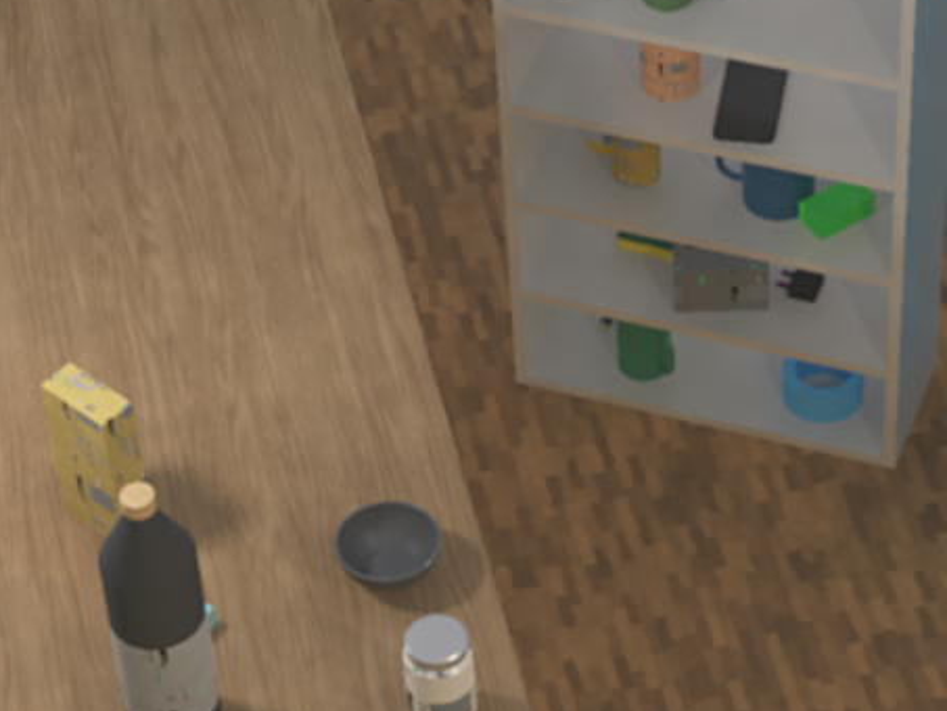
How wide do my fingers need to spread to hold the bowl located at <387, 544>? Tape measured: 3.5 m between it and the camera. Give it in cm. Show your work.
Depth ≈ 350.0 cm (your figure)
Edge pixels: (335, 545), (440, 545)
Apparent size = 440 - 335 = 105 px
Focal length ≈ 3690 px
Physical size = depth × apparent size / focal length = 350.0 × 105 / 3690 = 10.0 cm
